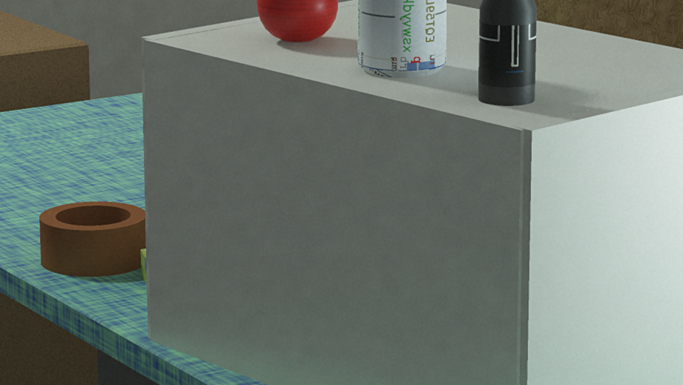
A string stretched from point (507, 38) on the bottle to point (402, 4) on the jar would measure 0.13 meters.
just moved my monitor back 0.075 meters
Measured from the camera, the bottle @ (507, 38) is 2 meters away.
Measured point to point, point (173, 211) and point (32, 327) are 1.55 meters apart.
